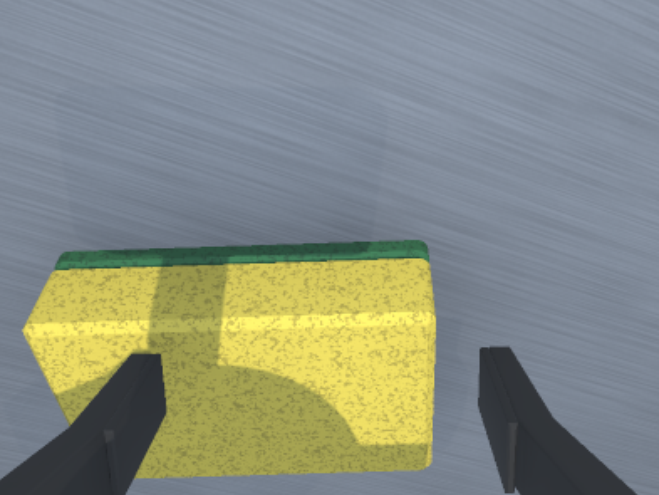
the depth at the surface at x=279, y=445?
About 18.5 centimetres.
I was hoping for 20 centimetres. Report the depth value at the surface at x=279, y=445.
About 18.5 centimetres.
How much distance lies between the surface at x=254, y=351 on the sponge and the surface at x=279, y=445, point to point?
About 3.6 centimetres.
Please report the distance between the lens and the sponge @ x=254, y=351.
About 16.3 centimetres.
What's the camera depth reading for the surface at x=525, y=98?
About 15 centimetres.
